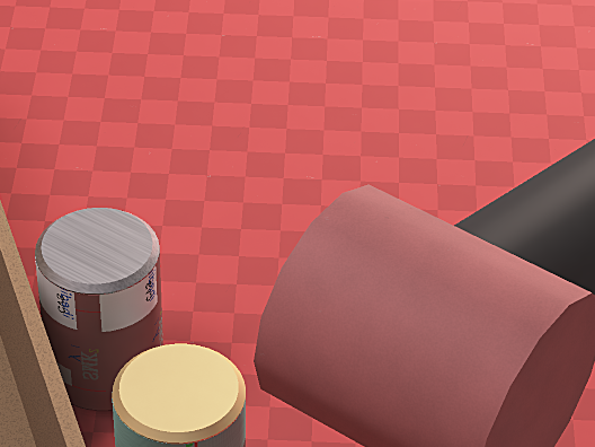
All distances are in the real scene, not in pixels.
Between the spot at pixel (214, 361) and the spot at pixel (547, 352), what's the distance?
Straight line: 41.2 centimeters.
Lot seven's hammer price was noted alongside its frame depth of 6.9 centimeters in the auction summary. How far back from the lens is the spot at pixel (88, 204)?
Roughly 134.4 centimeters from the viewpoint.
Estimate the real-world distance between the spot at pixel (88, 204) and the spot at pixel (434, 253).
Looks like 65.9 centimeters.
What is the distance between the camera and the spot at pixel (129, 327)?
Looks like 115.8 centimeters.
